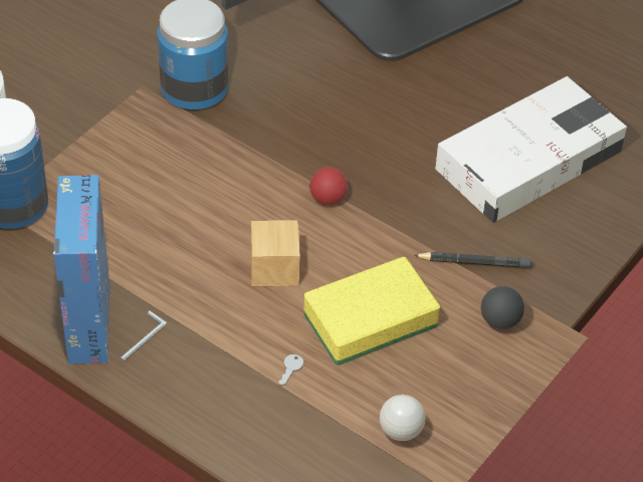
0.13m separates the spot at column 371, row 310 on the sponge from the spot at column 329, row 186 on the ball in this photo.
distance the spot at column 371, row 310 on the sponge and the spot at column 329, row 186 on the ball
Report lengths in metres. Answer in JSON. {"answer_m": 0.13}
